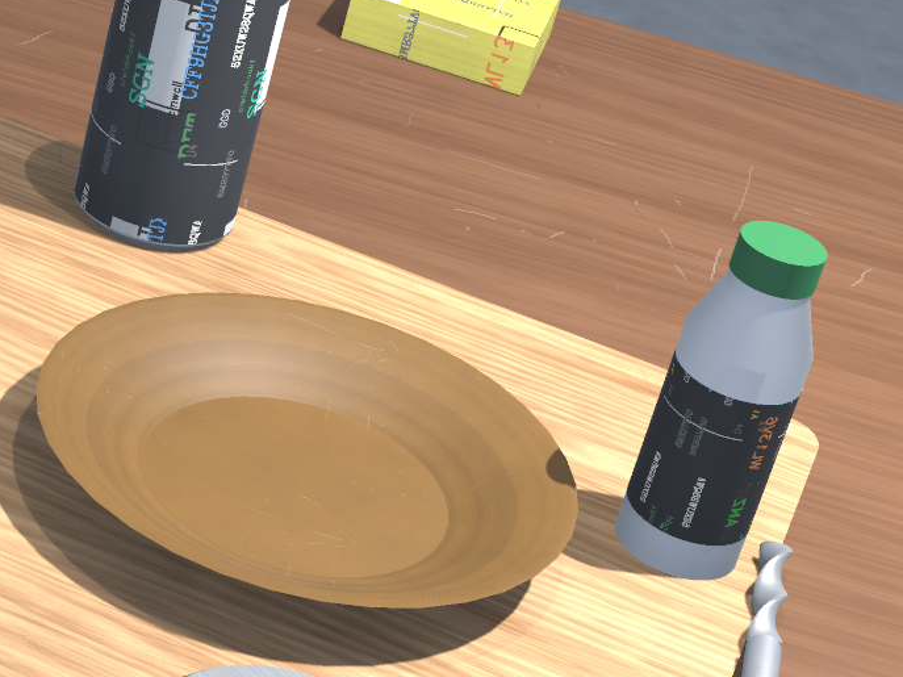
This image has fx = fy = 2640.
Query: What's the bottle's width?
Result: I'd say 0.044 m.
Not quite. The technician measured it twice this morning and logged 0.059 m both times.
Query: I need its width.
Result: 0.059 m wide.
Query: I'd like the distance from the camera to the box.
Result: Depth: 1.671 m.
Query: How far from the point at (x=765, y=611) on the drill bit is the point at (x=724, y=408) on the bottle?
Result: Straight line: 0.094 m.
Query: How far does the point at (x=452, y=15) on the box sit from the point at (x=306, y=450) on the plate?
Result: Straight line: 0.511 m.
